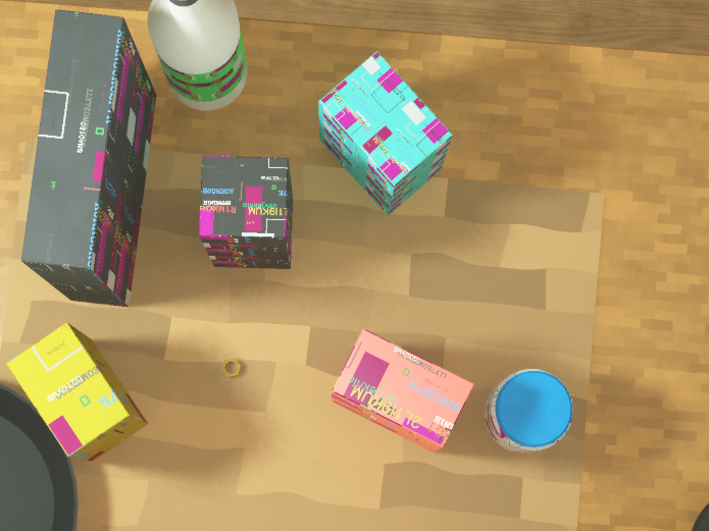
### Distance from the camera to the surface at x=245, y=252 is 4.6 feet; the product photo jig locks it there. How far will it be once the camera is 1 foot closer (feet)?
That comes to 3.6 feet.

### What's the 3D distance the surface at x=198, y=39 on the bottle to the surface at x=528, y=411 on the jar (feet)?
Straight line: 1.2 feet.

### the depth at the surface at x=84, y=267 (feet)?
The depth is 4.1 feet.

